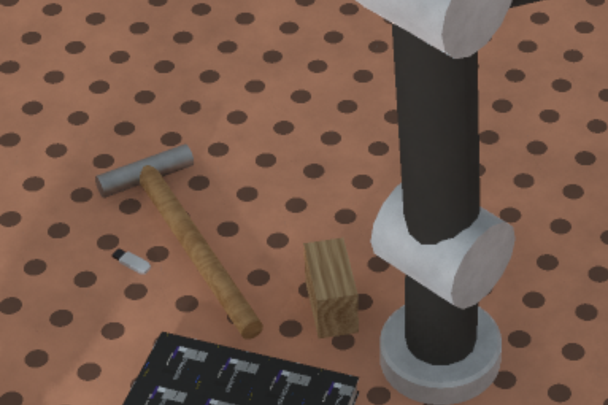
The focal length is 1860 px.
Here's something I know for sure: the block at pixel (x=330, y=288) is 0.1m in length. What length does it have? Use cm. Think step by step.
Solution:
Real span: about 10.0 cm (given)
No estimate is needed, so the answer is 10.0 cm.
